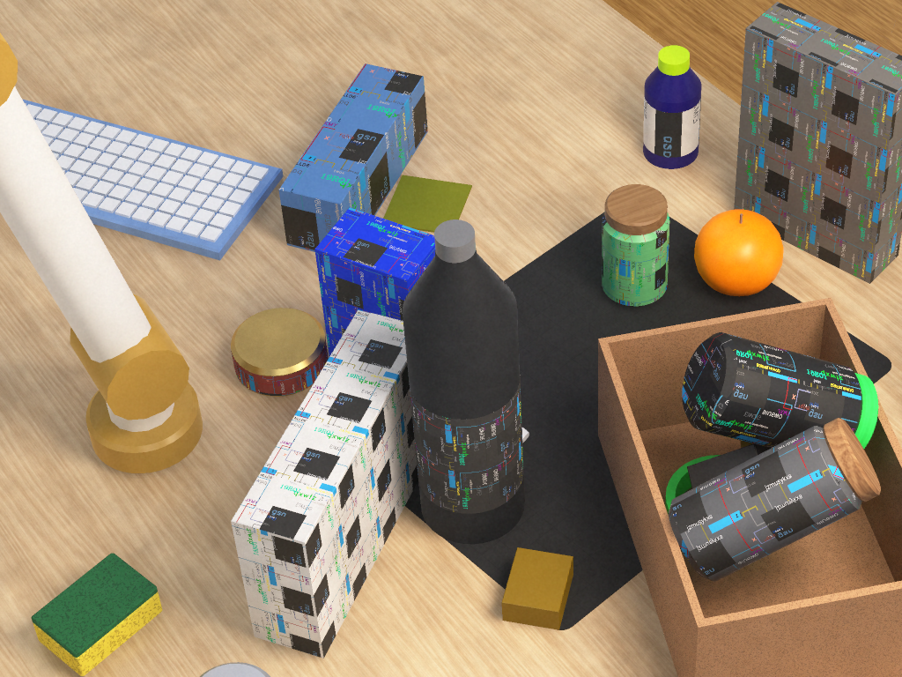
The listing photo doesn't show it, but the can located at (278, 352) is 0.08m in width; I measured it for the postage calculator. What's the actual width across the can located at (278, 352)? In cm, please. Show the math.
Real span = 8.0 cm (as stated)
Answer: 8.0 cm
